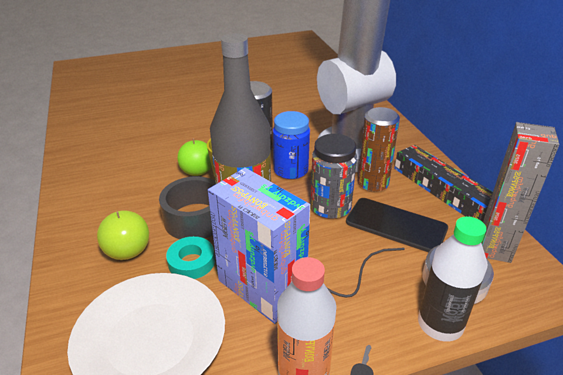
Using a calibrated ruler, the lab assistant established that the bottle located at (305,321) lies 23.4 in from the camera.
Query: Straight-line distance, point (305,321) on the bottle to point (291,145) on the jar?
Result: about 20 in
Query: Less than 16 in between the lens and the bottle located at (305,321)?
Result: nope
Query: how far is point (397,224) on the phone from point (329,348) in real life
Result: about 15 in
